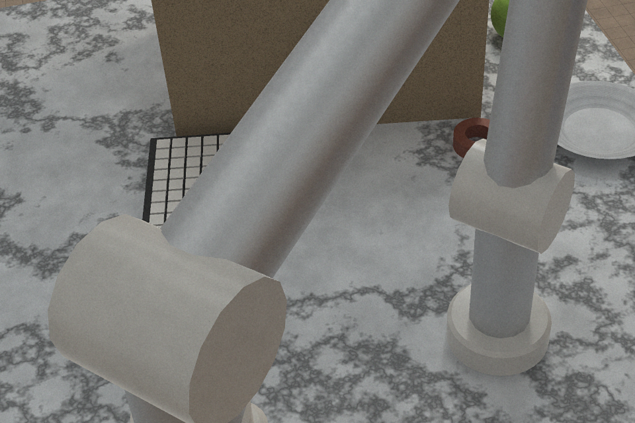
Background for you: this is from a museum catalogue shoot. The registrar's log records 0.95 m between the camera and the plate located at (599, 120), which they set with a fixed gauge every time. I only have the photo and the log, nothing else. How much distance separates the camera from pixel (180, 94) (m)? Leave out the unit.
0.94
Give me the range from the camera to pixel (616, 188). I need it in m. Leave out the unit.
0.89
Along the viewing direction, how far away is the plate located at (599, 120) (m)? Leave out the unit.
0.95
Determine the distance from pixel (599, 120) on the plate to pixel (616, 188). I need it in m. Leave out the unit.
0.09
